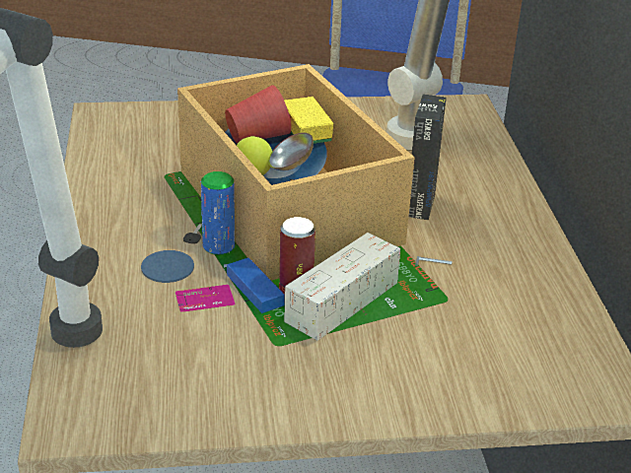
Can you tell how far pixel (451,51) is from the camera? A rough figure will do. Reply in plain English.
About 11 feet.
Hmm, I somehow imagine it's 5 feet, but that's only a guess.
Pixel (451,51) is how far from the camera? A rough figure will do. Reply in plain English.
11 feet or so.
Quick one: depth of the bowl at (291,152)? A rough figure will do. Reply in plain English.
Around 6 feet.
